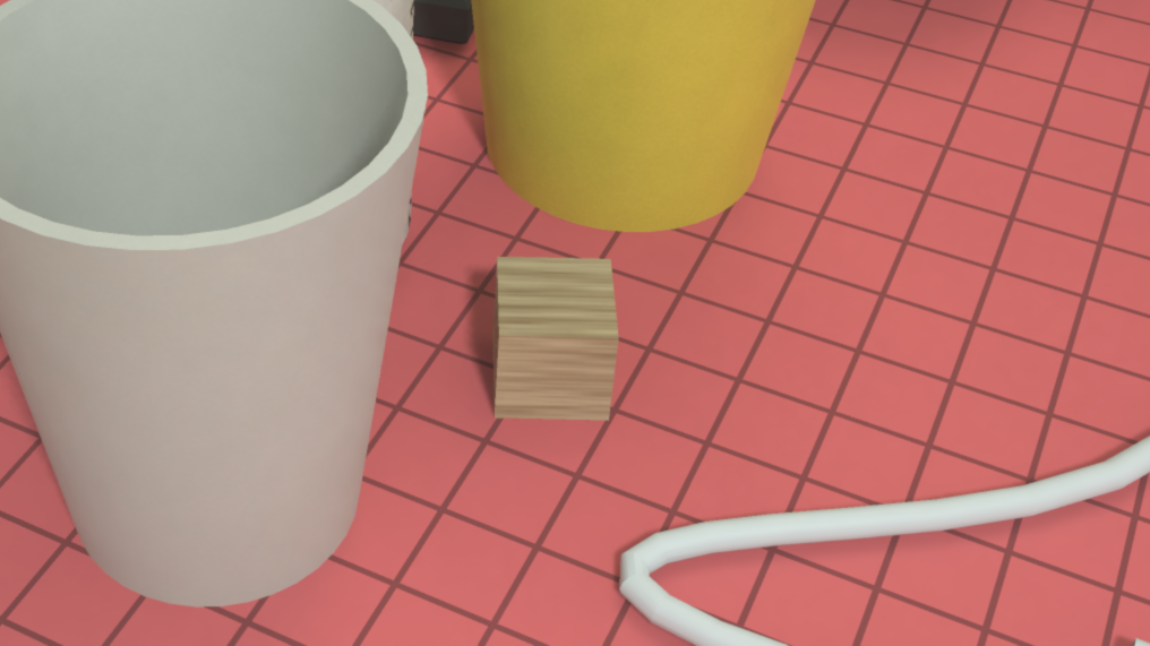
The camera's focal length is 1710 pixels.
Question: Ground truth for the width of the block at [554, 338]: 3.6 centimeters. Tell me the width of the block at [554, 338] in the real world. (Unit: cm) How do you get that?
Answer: Actual span = 3.6 cm (as stated)
Answer: 3.6 cm
